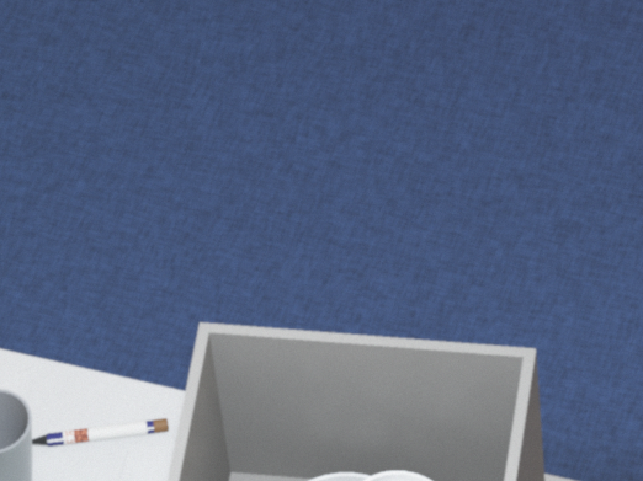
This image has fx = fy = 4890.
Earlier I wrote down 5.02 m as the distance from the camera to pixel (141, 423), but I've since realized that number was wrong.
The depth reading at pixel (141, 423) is 4.52 m.
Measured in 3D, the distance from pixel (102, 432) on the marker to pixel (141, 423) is 0.04 m.
